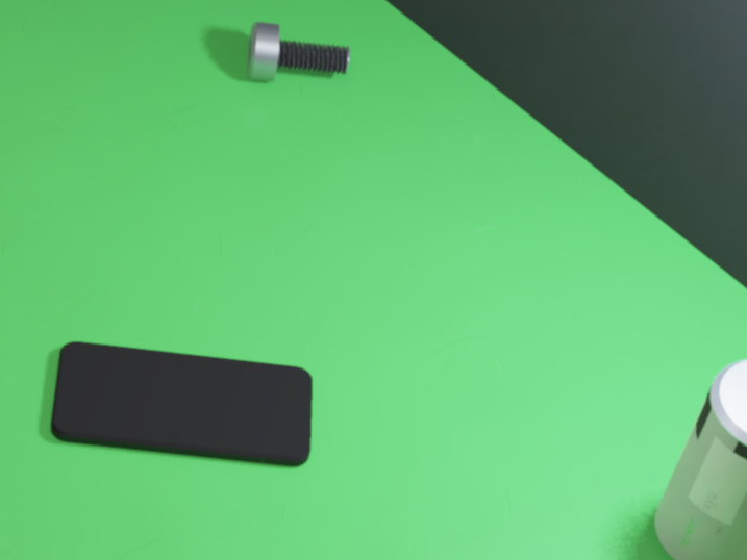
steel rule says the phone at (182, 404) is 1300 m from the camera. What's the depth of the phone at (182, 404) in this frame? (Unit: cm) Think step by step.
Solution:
1300 m can't be right, so I'll go by the picture.
Actual size ≈ 14.6 cm
Endpoints: (55, 389), (311, 418)
Size in the image = √((311 - 55)² + (418 - 389)²) = 258 px
Focal length ≈ 2240 px
Distance from the camera = focal length · actual size / size in the image = 2240 · 14.6 / 258 = 126.8 cm
